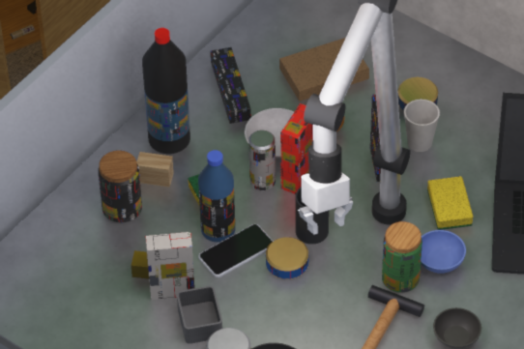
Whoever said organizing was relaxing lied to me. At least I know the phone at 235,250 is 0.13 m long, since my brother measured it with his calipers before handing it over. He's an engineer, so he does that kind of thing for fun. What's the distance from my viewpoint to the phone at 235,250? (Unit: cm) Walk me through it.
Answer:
Actual size ≈ 13.0 cm (given)
Edges: (206, 267), (266, 234)
Size in pixels = √((266 - 206)² + (267 - 234)²) = 68 px
Focal length ≈ 2110 px
Distance = focal length · actual size / size in pixels = 2110 · 13.0 / 68 = 403.4 cm
